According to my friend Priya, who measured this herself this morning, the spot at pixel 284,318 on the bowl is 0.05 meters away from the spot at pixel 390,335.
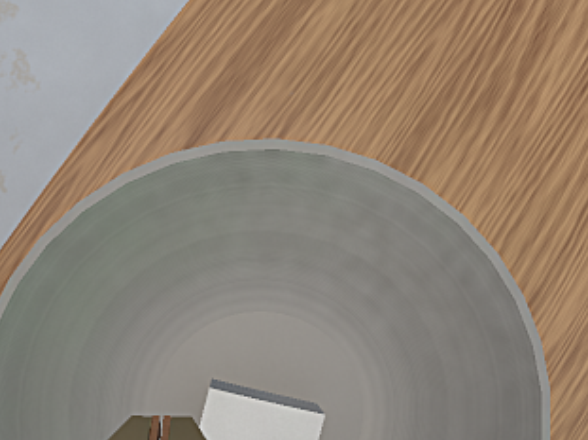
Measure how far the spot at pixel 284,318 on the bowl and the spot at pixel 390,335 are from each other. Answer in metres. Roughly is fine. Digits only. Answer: 0.05
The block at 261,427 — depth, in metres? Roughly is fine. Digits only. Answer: 0.28
